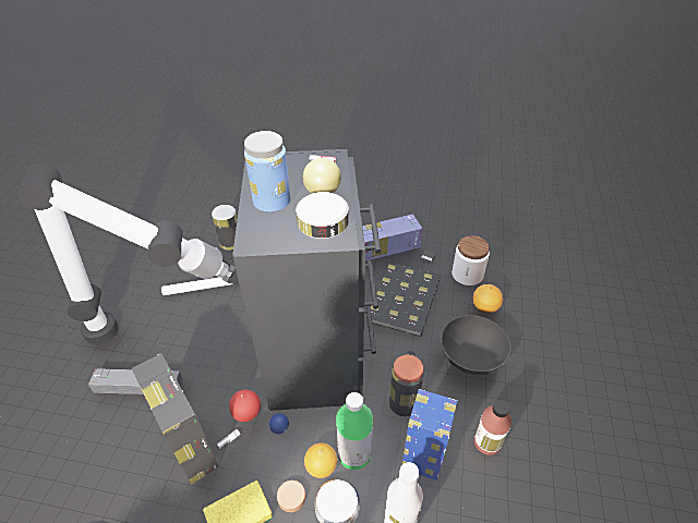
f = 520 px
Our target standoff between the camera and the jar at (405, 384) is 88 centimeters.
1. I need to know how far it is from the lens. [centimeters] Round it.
I'd say 104 centimeters.
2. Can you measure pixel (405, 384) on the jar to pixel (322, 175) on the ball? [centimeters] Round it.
It's about 45 centimeters.
